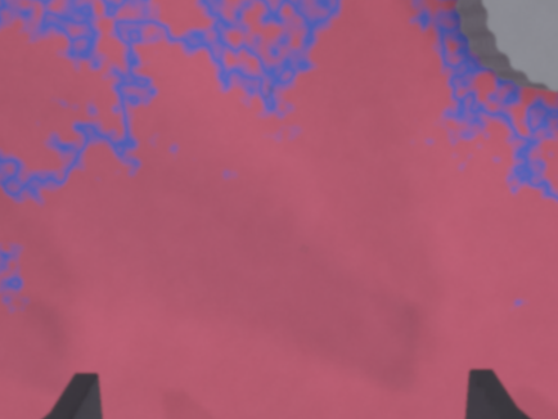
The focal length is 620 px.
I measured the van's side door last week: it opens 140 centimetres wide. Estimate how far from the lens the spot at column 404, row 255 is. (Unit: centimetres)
13
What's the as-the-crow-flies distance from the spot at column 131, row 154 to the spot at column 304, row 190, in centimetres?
3.6
